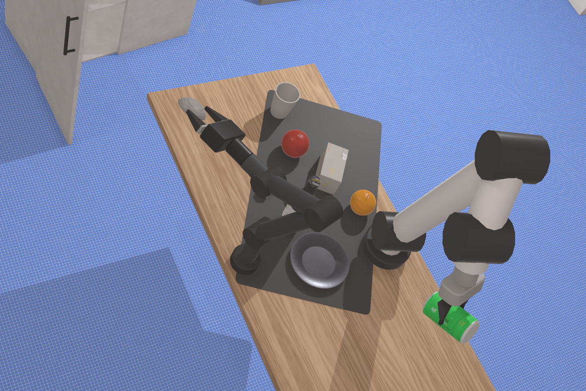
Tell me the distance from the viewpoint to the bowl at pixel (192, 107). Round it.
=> 1.8 m or so.
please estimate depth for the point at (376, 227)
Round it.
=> I'd estimate 2.1 m.
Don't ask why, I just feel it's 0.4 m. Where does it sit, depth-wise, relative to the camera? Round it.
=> It's about 2.1 m away.
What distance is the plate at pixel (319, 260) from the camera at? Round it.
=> The camera is 2.1 m from the plate at pixel (319, 260).
